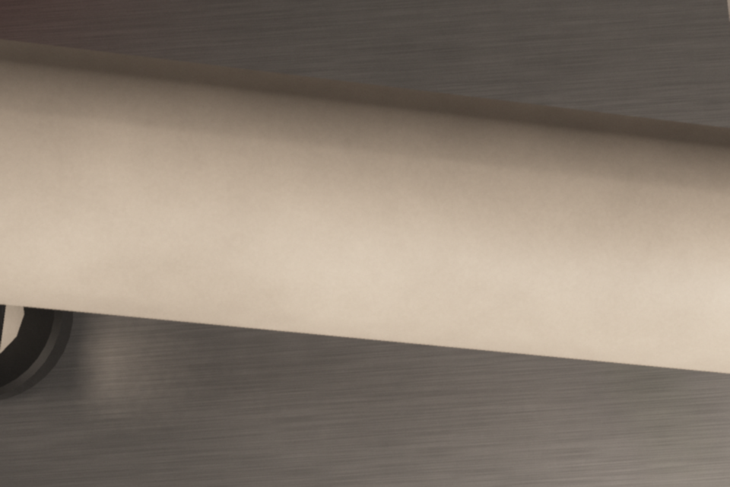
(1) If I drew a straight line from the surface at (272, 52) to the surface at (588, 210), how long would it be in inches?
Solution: About 22.3 inches
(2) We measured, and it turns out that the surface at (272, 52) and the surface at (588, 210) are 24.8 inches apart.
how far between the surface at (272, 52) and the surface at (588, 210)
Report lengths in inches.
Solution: 24.8 inches
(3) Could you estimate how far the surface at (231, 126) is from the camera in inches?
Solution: About 12.5 inches
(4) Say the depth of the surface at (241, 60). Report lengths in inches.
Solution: About 36.5 inches
